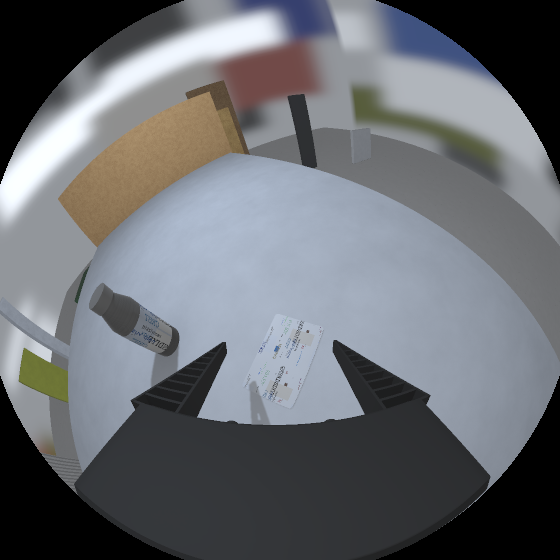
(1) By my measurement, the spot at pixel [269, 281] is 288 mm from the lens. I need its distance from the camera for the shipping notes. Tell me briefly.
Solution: According to the information above, 288 mm.
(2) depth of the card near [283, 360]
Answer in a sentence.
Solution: The depth is 211 mm.
